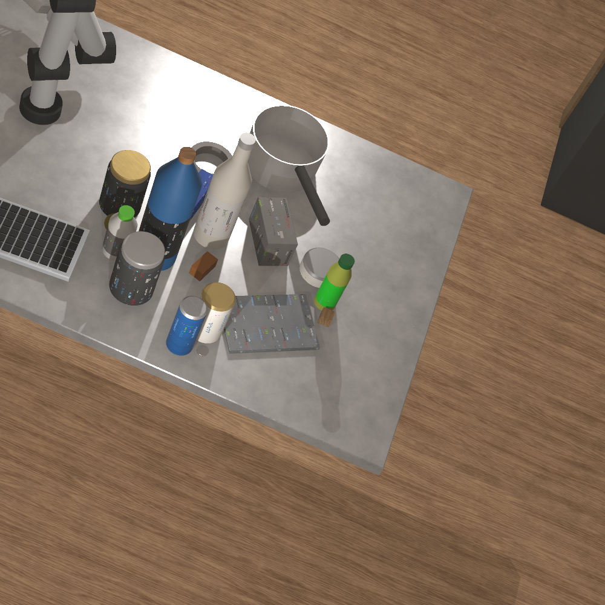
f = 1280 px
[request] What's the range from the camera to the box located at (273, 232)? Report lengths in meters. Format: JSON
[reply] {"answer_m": 2.58}
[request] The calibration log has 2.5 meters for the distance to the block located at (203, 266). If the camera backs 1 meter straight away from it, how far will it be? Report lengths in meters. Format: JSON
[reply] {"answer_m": 3.5}
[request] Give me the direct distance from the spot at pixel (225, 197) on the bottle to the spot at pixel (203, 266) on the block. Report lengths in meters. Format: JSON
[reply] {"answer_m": 0.15}
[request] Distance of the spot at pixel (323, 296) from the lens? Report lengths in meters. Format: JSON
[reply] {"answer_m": 2.52}
